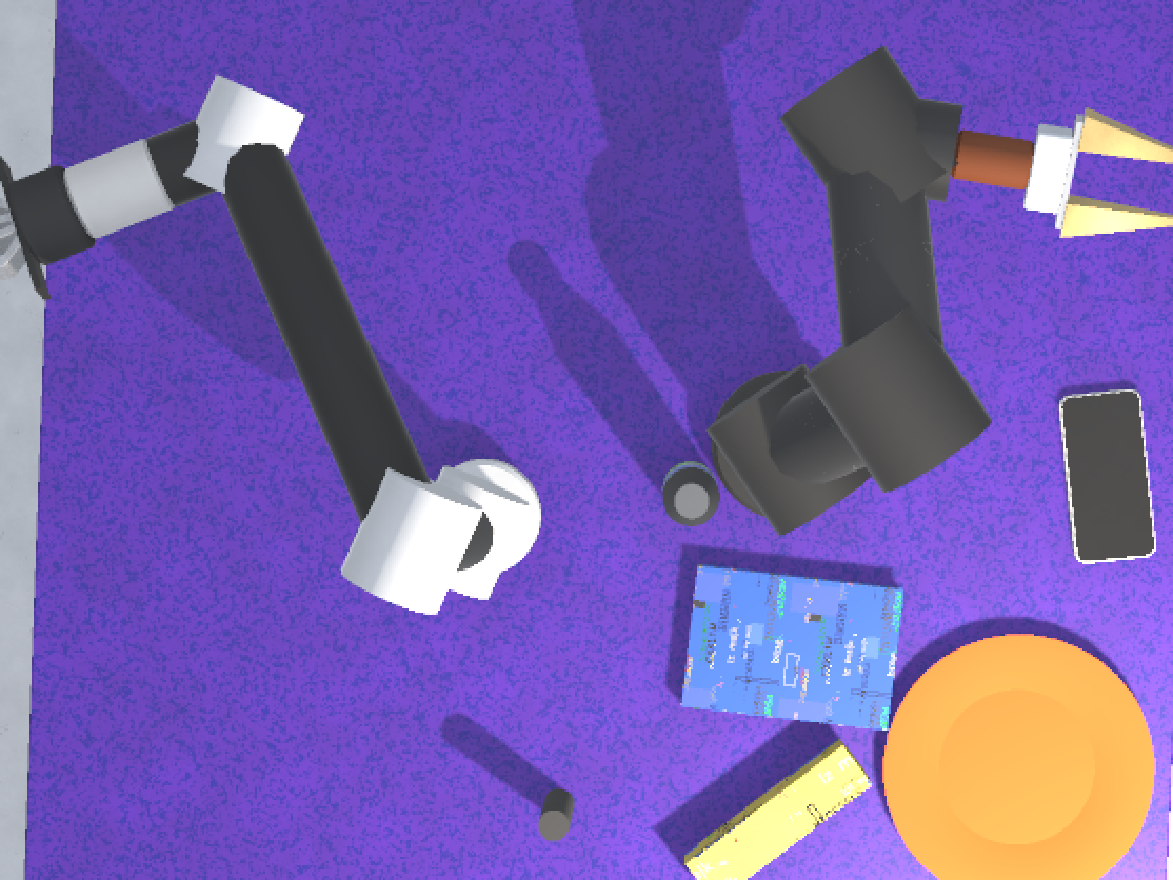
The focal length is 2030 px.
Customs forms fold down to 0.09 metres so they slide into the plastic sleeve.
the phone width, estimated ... 0.08 metres
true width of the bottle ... 0.05 metres
